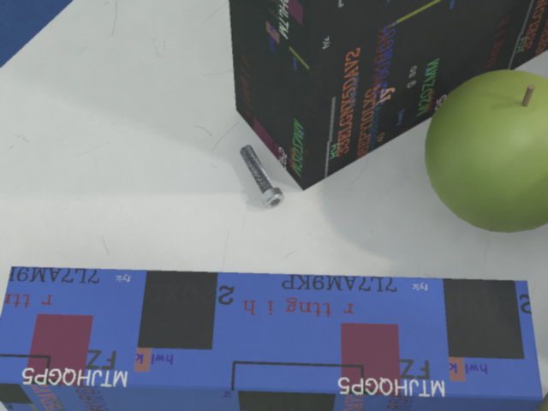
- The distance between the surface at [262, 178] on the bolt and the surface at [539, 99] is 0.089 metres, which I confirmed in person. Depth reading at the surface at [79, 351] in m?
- roughly 0.227 metres
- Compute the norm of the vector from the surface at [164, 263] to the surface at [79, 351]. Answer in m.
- roughly 0.053 metres
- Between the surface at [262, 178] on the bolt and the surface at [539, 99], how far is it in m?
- 0.089 metres
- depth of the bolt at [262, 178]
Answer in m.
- roughly 0.284 metres
